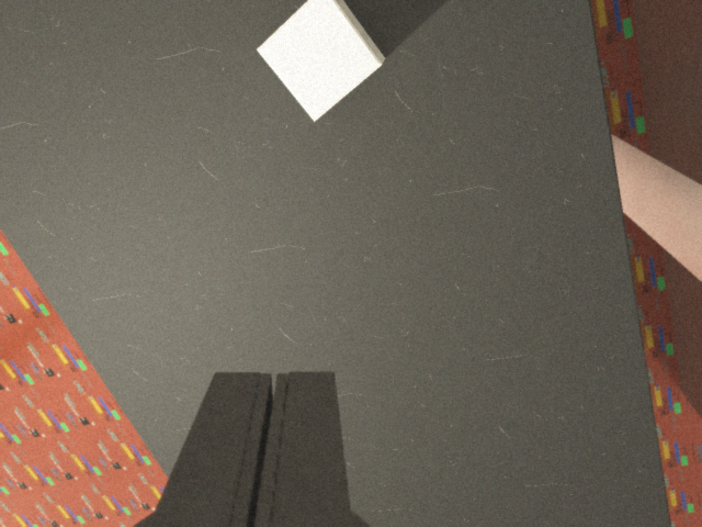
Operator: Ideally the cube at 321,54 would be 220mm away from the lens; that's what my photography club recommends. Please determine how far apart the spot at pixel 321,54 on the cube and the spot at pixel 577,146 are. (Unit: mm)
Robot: 205
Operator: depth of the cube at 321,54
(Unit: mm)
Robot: 323
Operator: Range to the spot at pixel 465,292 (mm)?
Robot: 449
